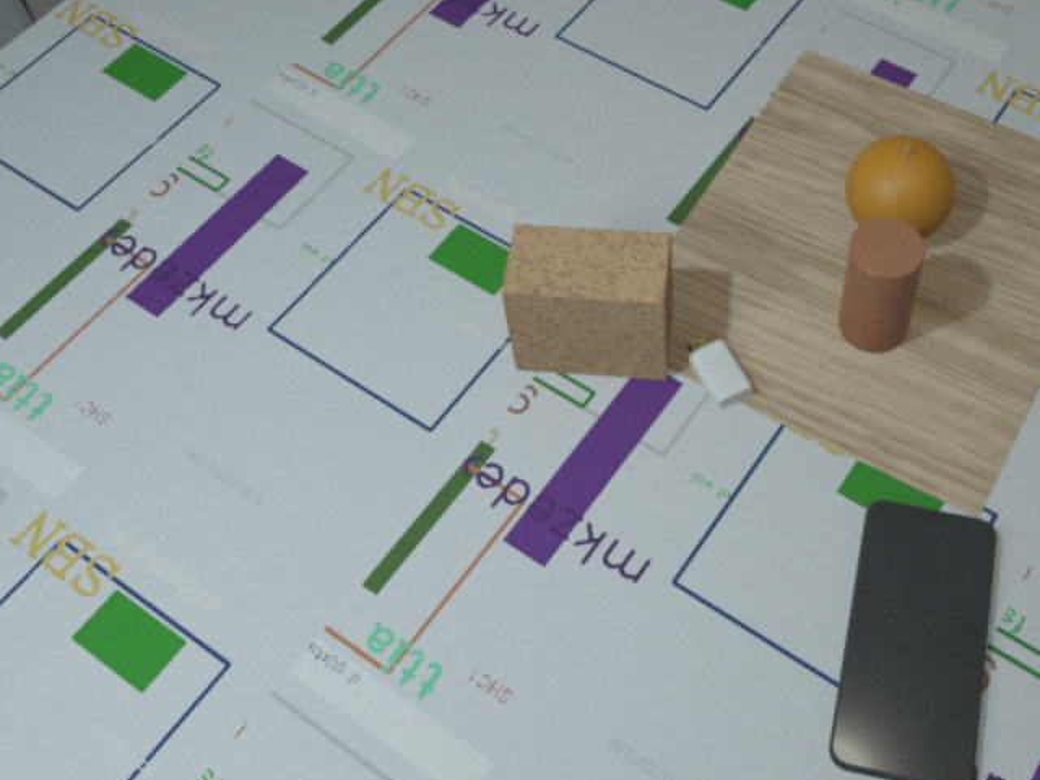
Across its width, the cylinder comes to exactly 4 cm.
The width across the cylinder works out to 4 cm.
